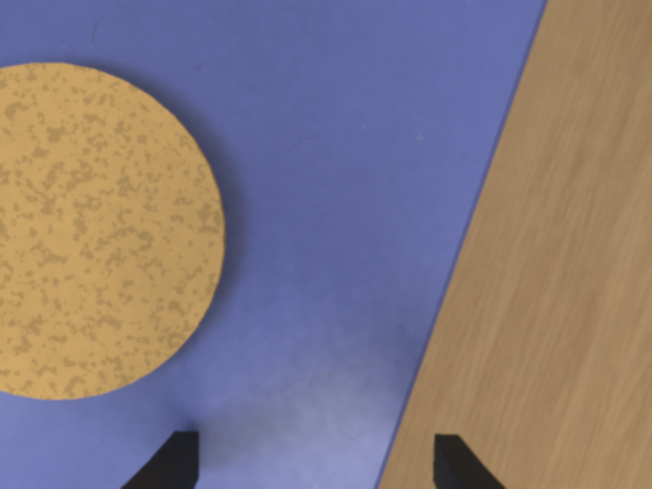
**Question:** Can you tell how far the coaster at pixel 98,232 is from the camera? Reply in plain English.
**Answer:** Roughly 141 millimeters.

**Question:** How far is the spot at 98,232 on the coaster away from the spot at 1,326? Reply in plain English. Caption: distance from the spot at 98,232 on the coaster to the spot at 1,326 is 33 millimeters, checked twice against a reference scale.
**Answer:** Straight line: 33 millimeters.

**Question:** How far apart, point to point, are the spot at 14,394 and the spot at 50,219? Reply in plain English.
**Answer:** It comes to 44 millimeters.

